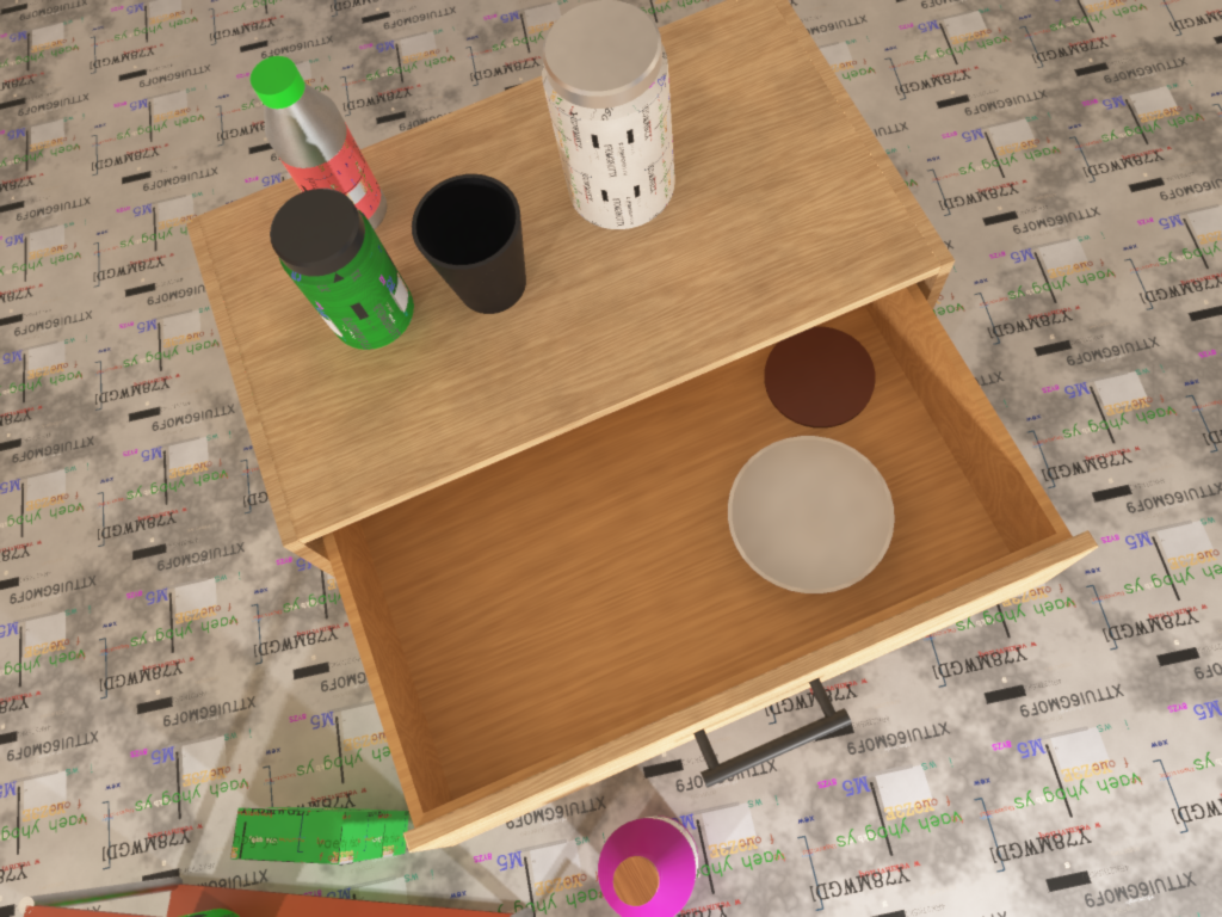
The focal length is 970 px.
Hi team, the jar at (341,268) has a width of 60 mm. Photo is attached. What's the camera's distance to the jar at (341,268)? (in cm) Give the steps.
Physical size = 6.0 cm (as stated)
Endpoints: (306, 298), (379, 240)
Apparent size = sqrt((379 - 306)^2 + (298 - 240)^2) = 93 px
Depth = focal length * physical size / apparent size = 970 * 6.0 / 93 = 62.6 cm
